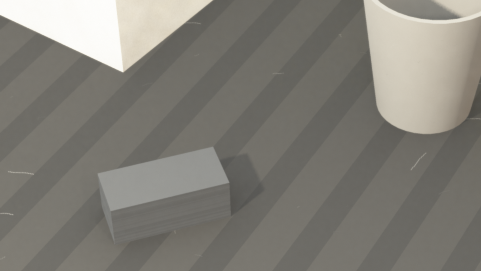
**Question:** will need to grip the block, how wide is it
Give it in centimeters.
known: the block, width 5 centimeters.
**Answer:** 5

